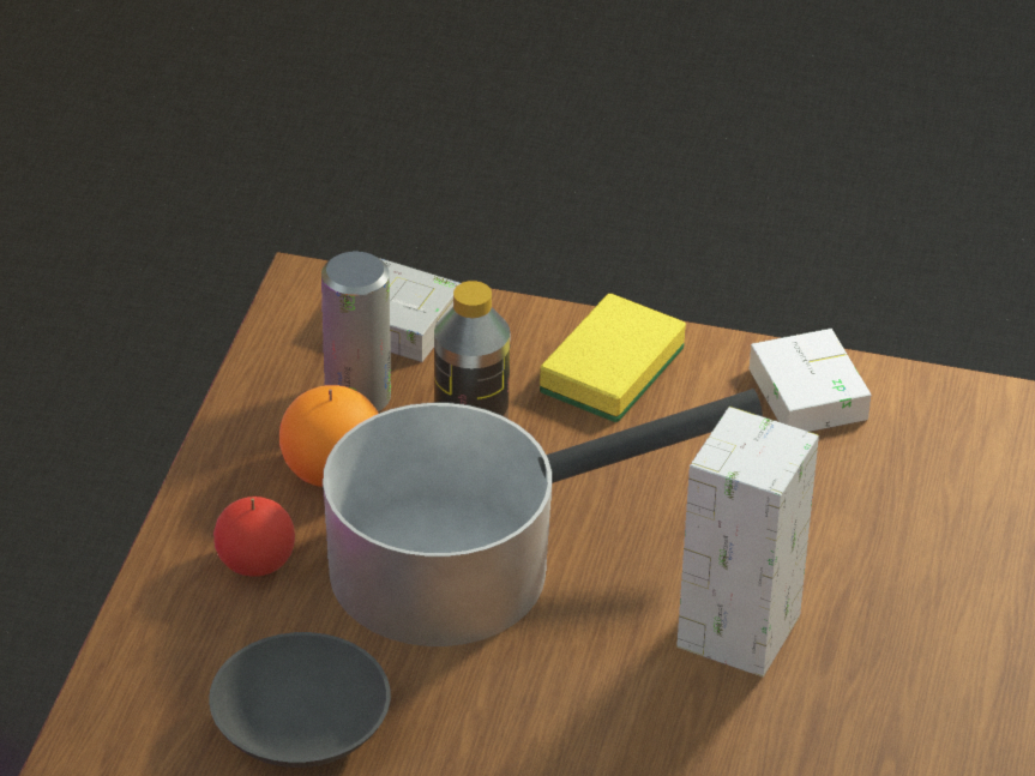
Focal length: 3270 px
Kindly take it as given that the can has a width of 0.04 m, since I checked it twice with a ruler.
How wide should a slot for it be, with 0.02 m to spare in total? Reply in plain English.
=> That would be 0.06 m.
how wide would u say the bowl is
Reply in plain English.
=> 0.1 m wide.
